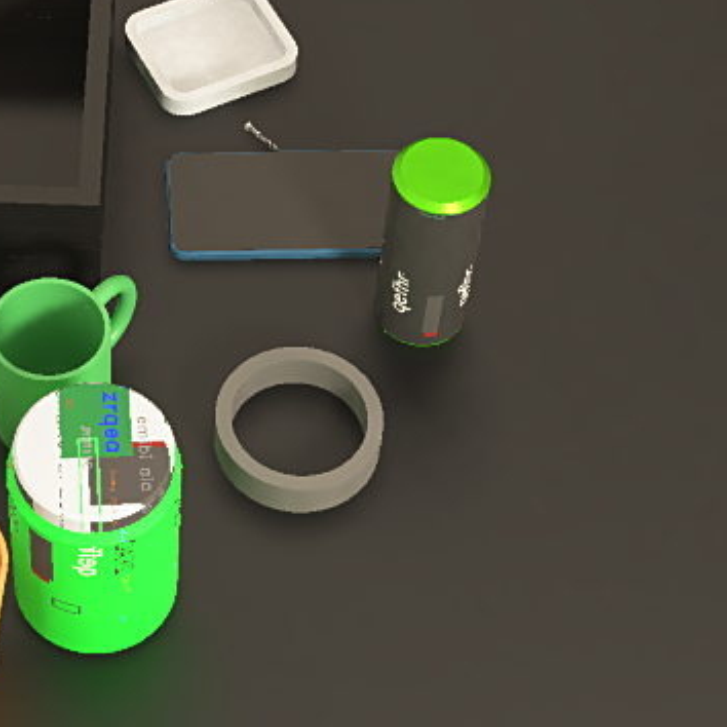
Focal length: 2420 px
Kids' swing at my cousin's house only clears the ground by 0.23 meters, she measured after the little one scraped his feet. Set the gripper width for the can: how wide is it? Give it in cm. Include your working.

Depth ≈ 132.8 cm
Endpoints: (384, 233), (477, 249)
Span in pixels = √((477 - 384)² + (249 - 233)²) = 94 px
Physical span = depth × span in pixels / focal length = 132.8 × 94 / 2420 = 5.2 cm
